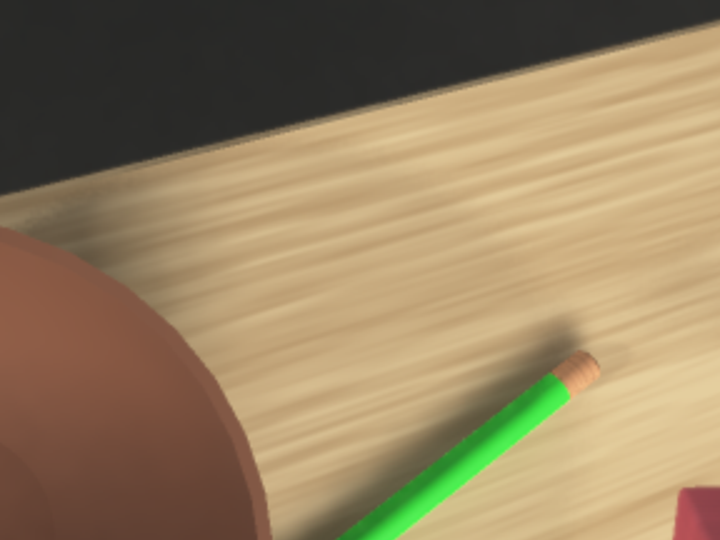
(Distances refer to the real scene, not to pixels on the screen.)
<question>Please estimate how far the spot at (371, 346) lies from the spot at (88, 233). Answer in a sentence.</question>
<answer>In the real scene, the spot at (371, 346) and the spot at (88, 233) are separated by 80 mm, point to point.</answer>
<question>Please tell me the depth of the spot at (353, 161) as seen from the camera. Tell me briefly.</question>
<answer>The depth at the spot at (353, 161) is 273 mm.</answer>
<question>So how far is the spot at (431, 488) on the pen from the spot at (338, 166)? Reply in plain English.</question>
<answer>Straight-line distance, the spot at (431, 488) on the pen to the spot at (338, 166): 90 mm.</answer>
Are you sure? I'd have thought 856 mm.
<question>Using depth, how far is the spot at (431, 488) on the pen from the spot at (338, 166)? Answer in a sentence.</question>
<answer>The distance from the spot at (431, 488) on the pen to the spot at (338, 166) is 90 mm.</answer>
